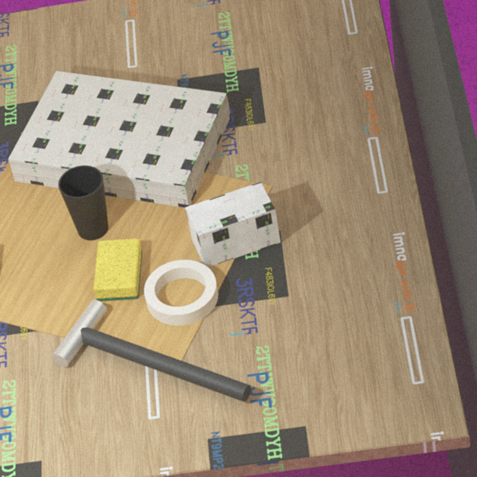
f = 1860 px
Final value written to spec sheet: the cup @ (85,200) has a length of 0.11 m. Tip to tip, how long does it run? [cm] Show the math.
True span ≈ 11.0 cm (as stated)
There's nothing to calculate: the length is 11.0 cm.
